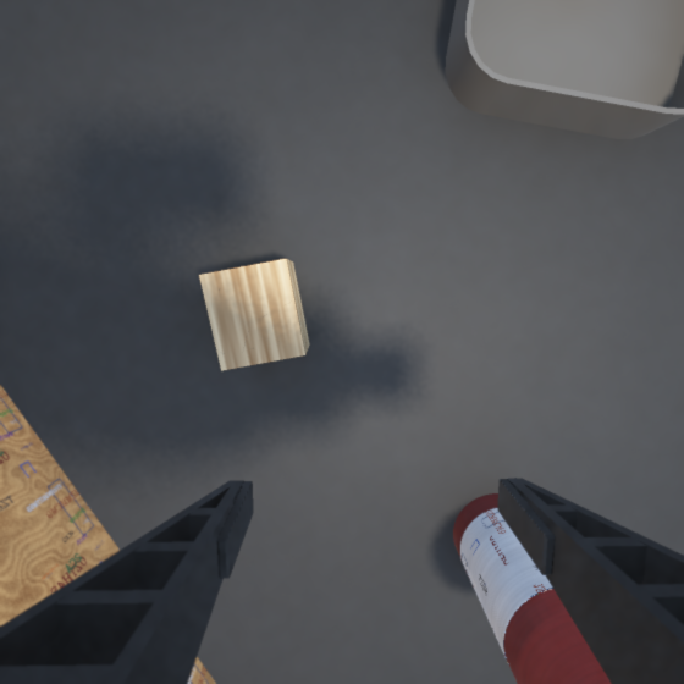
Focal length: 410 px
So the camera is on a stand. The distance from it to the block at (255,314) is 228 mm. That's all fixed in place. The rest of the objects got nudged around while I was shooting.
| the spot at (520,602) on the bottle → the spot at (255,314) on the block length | 198 mm |
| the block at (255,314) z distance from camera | 228 mm |
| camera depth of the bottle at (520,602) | 201 mm |
